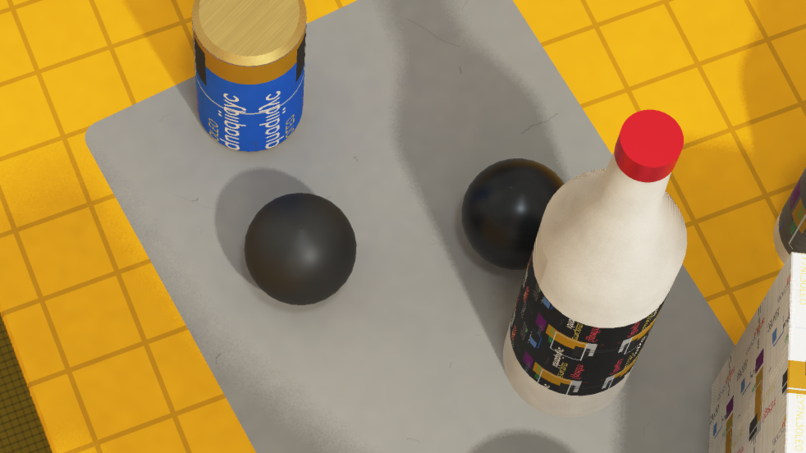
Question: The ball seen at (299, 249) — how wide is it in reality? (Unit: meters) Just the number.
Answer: 0.065

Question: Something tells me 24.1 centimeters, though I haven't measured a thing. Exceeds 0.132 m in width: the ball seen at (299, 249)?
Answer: no

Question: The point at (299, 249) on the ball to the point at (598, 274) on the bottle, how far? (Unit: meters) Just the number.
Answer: 0.215

